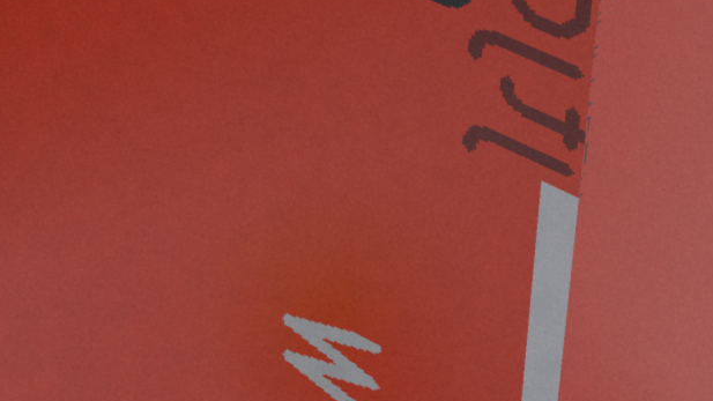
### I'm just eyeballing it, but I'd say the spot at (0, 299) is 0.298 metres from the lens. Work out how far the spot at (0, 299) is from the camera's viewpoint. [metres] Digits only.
0.304

